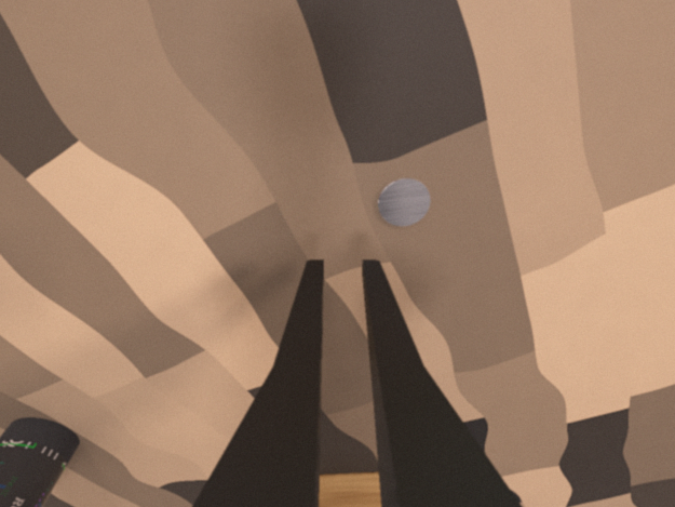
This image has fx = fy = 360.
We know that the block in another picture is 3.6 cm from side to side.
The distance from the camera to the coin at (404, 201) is 14.6 cm.
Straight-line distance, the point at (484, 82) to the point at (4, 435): 32.7 cm.
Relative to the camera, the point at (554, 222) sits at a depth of 15.4 cm.
